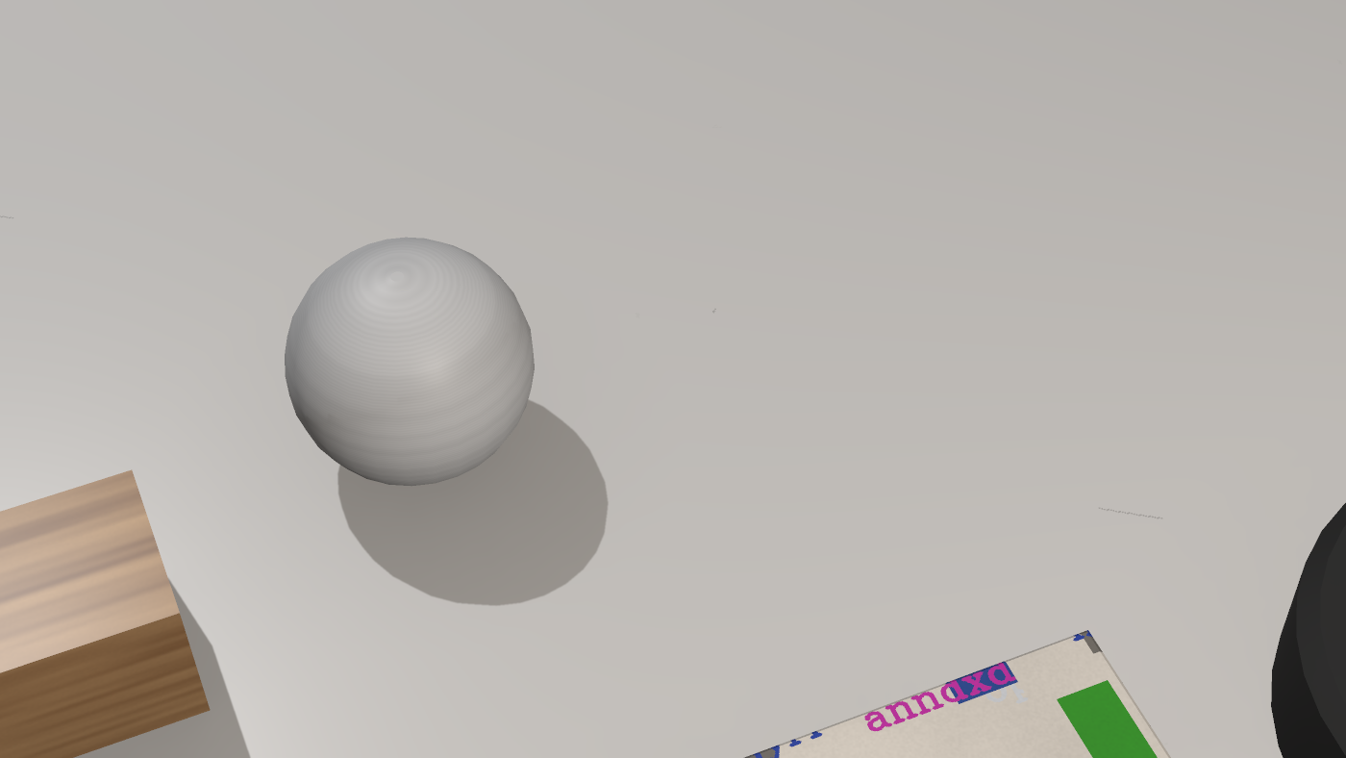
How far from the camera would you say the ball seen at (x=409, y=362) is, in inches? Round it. 19 inches
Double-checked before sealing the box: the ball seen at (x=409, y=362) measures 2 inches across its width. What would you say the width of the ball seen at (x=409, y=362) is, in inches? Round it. 2 inches
